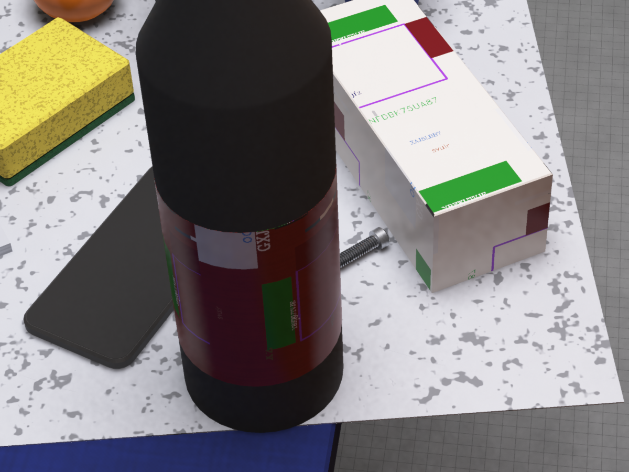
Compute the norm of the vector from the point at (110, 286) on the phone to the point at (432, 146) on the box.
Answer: 7.9 inches
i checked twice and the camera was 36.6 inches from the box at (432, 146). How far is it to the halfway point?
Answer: 18.3 inches
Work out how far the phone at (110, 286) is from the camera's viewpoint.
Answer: 37 inches
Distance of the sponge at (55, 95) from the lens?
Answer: 40.1 inches
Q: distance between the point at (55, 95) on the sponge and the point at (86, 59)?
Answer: 1.5 inches
